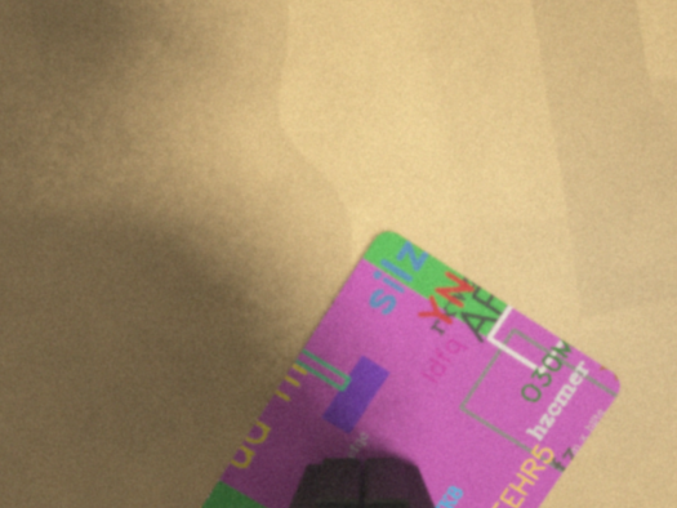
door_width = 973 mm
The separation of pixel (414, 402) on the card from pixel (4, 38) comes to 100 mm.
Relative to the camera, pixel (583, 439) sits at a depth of 117 mm.
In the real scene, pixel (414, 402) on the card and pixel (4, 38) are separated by 100 mm, point to point.
